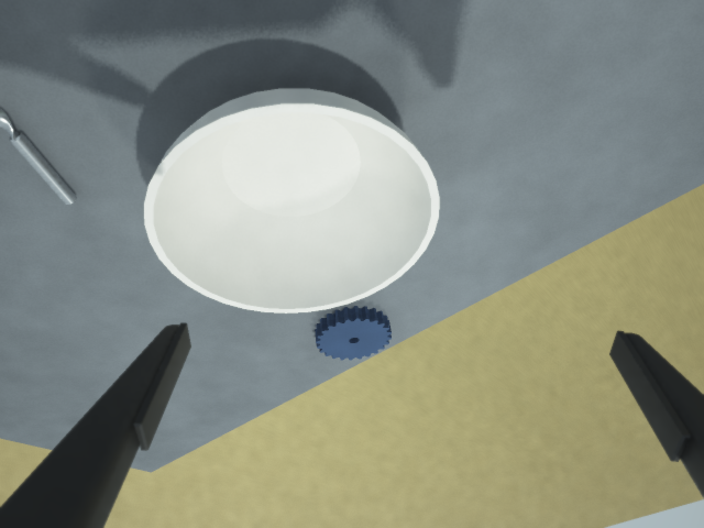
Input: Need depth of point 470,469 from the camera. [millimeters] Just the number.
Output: 2700
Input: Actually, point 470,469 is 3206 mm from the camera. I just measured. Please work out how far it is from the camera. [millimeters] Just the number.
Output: 3206
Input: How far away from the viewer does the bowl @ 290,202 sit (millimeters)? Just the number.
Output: 282
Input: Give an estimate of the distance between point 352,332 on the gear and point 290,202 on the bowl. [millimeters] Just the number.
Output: 123
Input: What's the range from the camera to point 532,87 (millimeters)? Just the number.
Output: 252
